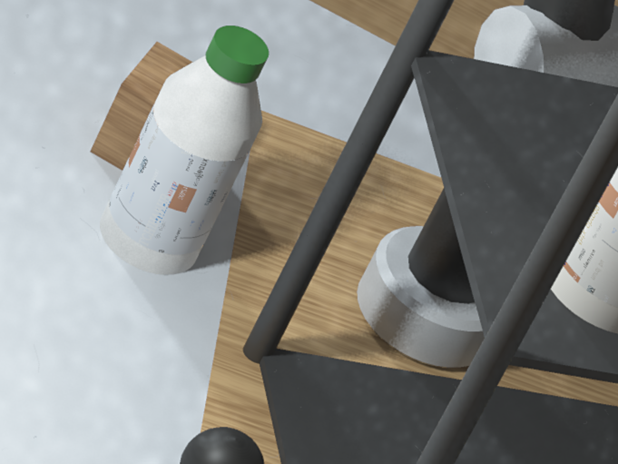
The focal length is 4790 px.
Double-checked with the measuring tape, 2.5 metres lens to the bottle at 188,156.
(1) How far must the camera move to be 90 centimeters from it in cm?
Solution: 160 centimeters.
